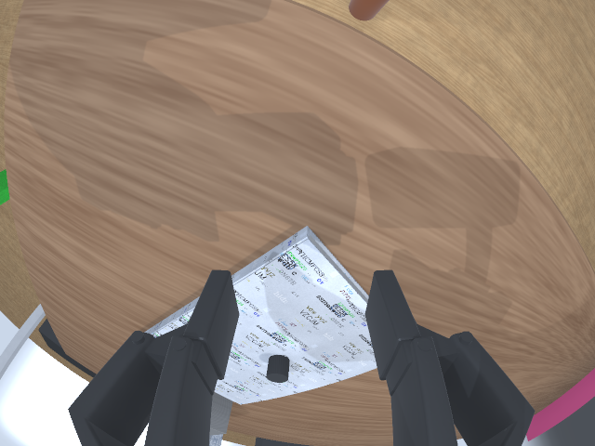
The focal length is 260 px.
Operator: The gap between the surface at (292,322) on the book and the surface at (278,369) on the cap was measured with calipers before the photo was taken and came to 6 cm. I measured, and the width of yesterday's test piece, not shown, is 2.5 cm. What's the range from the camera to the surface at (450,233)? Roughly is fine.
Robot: 18 cm.
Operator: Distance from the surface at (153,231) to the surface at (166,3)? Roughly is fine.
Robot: 18 cm.
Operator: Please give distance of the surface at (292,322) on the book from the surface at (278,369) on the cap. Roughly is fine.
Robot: 6 cm.
